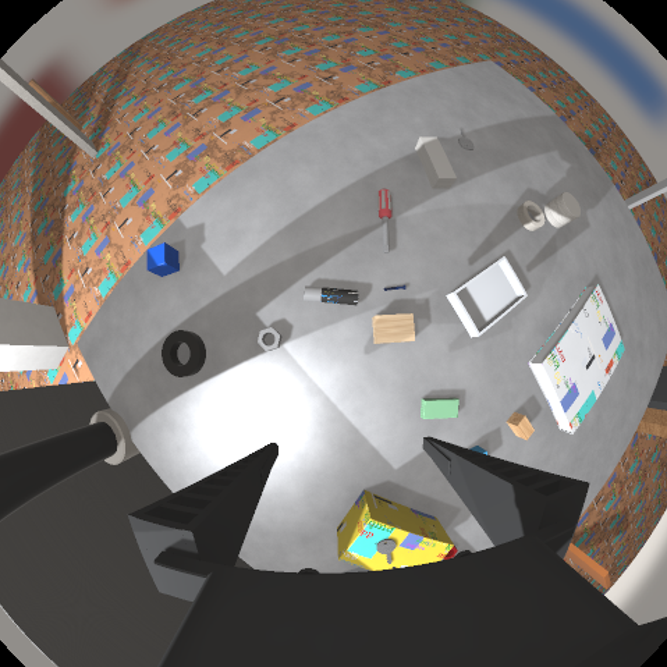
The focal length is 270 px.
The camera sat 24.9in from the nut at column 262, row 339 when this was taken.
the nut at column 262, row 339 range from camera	24.9in
